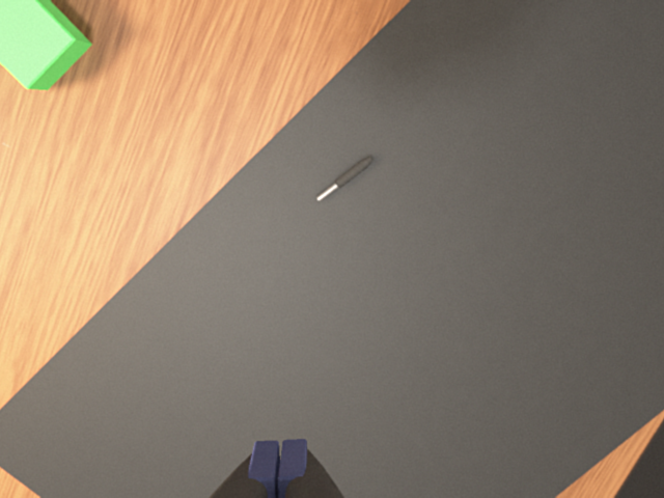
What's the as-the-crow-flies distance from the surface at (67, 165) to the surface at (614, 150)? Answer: About 15.4in
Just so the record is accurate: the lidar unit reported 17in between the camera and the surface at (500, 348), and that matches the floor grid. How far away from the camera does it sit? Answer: 17in
